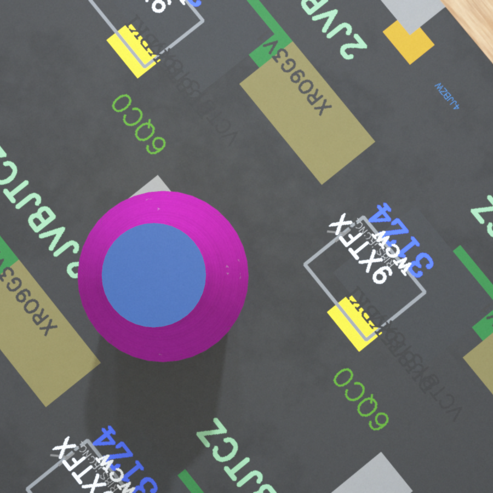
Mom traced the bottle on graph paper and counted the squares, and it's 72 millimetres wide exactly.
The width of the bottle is 72 millimetres.
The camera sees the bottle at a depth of 256 millimetres.
